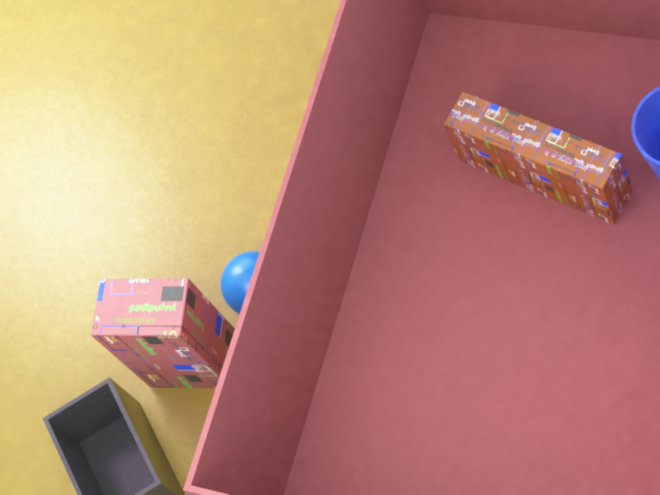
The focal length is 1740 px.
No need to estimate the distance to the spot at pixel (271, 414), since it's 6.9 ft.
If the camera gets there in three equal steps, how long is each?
2.3 ft
